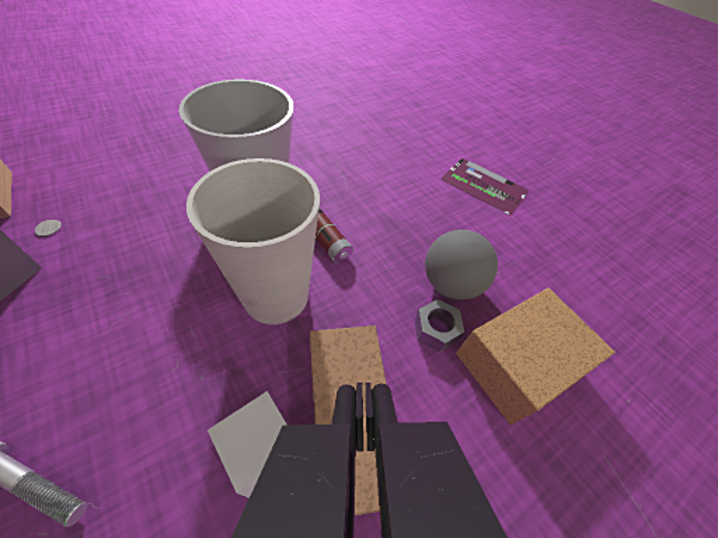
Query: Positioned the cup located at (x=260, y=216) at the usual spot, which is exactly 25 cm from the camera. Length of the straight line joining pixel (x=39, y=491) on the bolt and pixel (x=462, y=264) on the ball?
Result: 29 cm
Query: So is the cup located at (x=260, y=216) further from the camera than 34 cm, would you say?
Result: no
